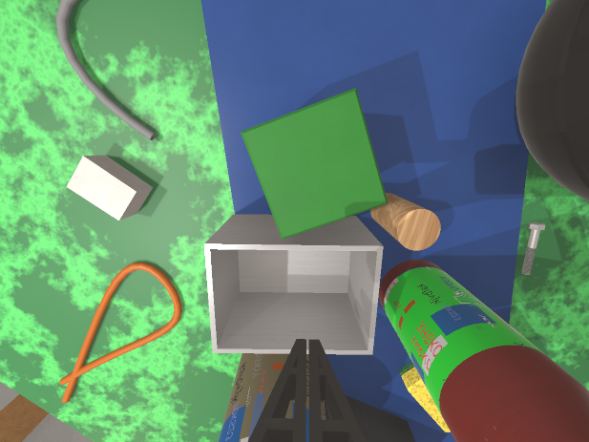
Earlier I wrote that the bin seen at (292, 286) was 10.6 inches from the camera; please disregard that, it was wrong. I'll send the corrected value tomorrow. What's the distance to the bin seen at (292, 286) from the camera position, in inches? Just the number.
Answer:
9.3
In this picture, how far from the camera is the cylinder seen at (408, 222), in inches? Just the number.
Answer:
6.3
